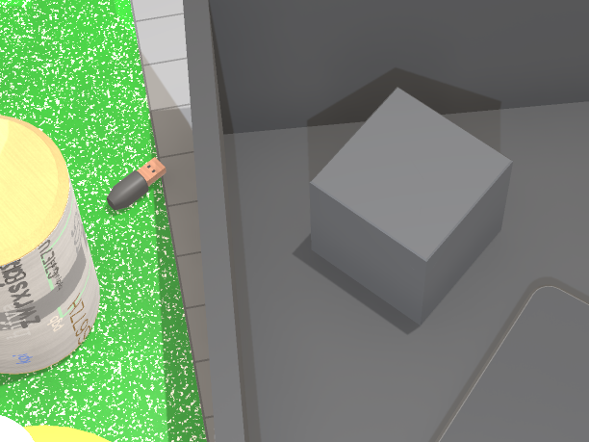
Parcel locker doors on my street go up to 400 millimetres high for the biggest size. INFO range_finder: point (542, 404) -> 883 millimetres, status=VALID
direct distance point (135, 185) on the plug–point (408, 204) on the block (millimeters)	173
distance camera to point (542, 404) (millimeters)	883
